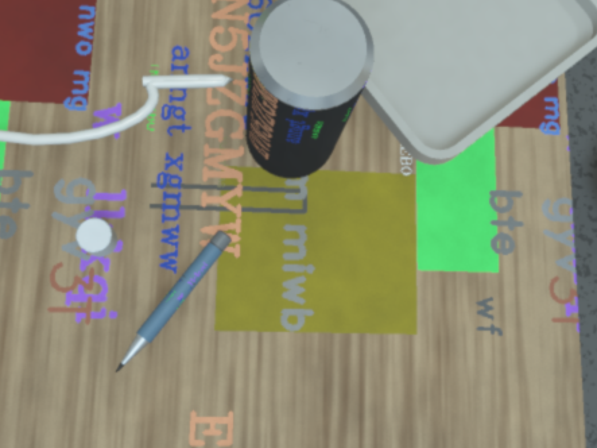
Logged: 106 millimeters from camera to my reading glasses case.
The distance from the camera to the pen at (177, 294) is 400 millimeters.
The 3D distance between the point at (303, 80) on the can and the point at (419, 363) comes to 194 millimeters.
